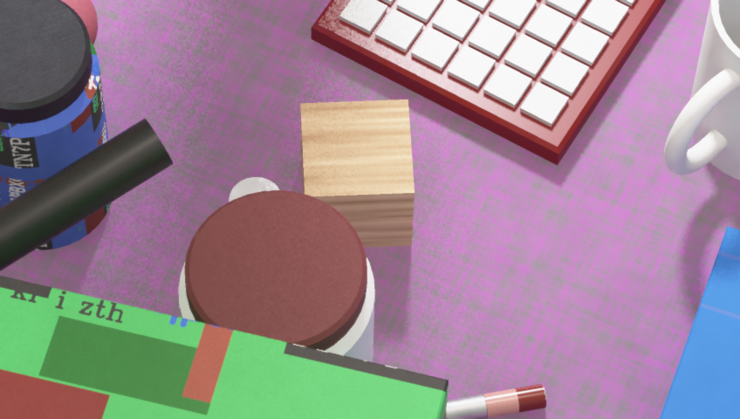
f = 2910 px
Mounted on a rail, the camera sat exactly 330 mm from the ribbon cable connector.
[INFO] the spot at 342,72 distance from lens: 1339 mm.
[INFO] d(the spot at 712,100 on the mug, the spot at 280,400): 301 mm.
